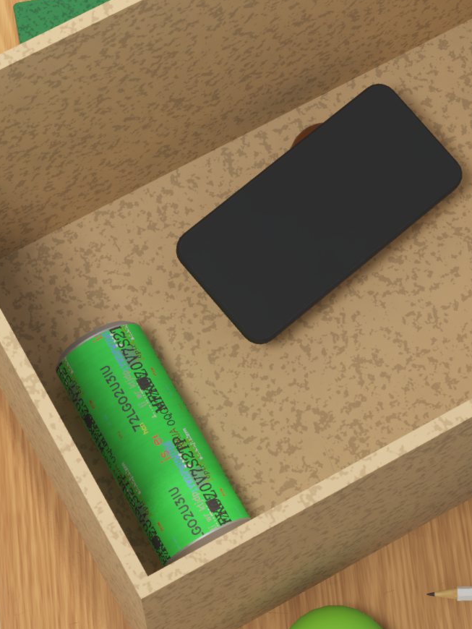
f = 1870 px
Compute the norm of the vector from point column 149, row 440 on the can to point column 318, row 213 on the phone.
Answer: Straight line: 16.1 cm.
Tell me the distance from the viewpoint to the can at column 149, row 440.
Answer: Roughly 99.2 cm.
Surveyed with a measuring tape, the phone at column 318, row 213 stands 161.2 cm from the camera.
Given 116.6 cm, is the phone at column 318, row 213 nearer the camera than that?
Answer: no
